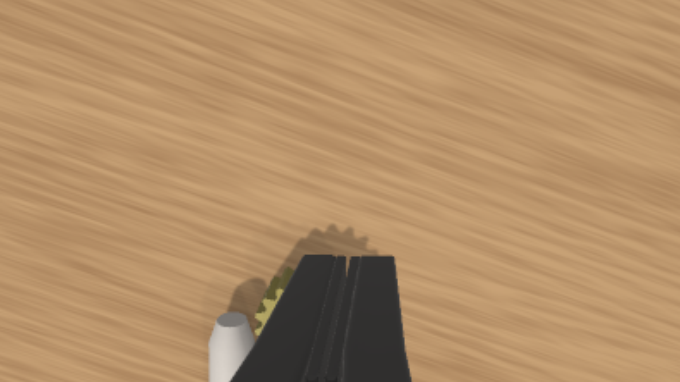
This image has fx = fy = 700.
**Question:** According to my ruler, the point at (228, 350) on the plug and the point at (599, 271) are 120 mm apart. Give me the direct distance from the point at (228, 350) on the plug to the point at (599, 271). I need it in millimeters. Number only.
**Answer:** 120

